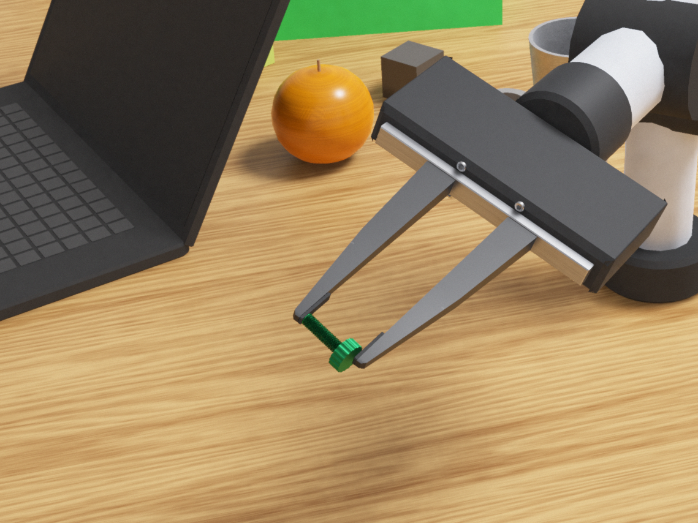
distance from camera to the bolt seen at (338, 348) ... 61 cm
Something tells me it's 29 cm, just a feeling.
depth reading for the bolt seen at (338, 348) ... 61 cm
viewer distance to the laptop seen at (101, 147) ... 124 cm
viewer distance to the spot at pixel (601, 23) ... 81 cm
